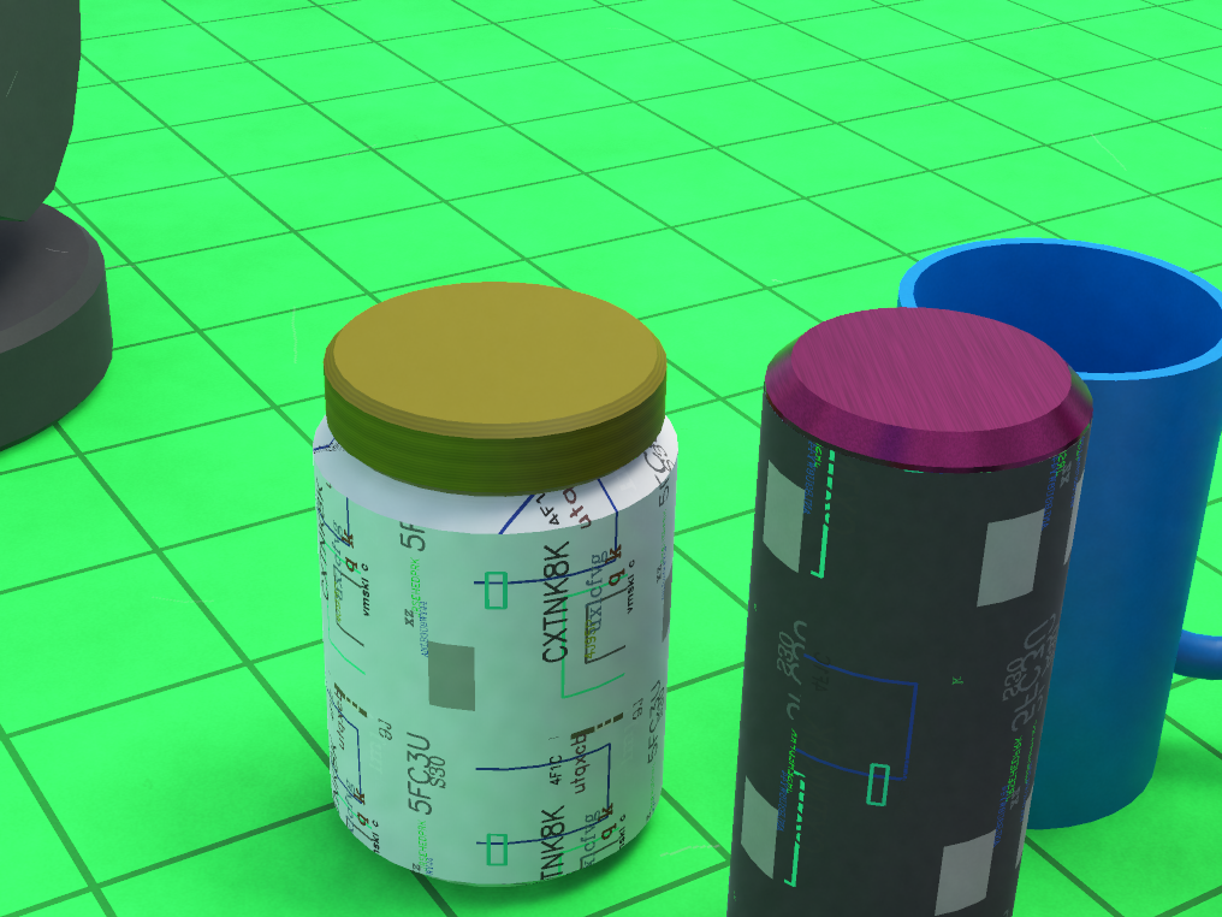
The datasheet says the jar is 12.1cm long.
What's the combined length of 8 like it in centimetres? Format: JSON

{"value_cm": 96.8}

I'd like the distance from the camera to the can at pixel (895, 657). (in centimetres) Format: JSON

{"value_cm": 33.1}

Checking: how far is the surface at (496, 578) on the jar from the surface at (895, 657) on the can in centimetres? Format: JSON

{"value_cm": 8.3}

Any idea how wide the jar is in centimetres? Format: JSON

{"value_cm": 6.8}

